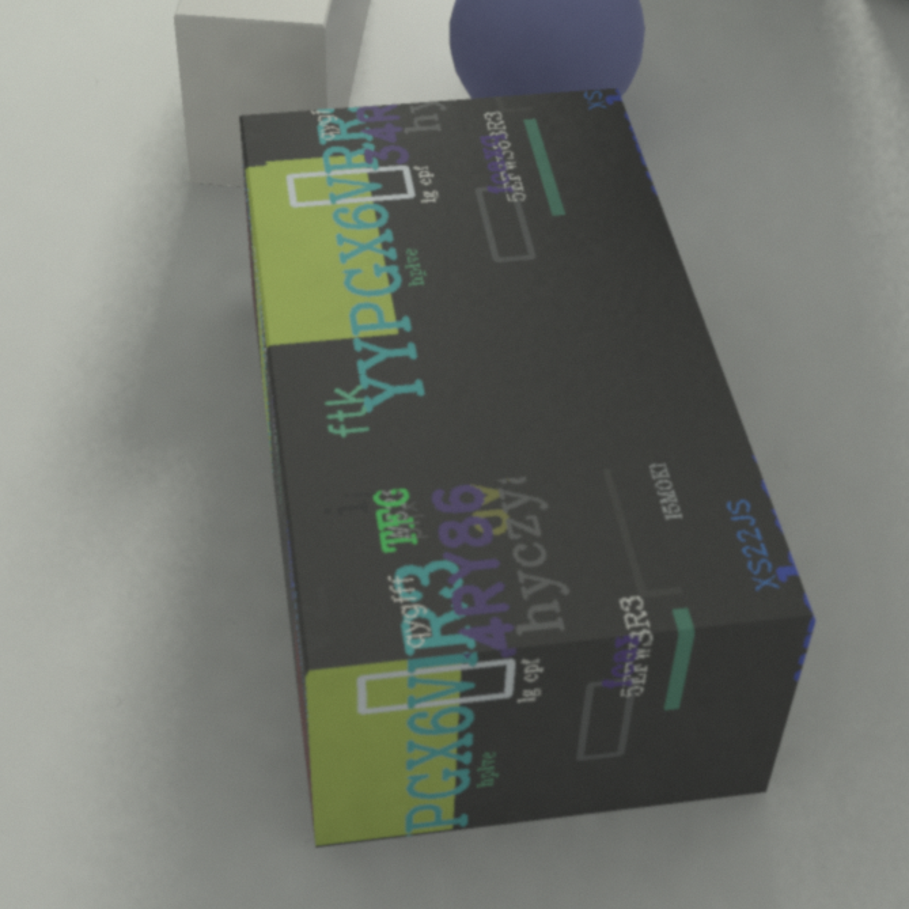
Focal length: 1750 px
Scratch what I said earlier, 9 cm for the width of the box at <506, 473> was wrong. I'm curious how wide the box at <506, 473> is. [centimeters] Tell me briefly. 9.6 cm, roughly.
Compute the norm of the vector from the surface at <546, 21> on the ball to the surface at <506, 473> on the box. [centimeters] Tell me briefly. Roughly 18 cm.
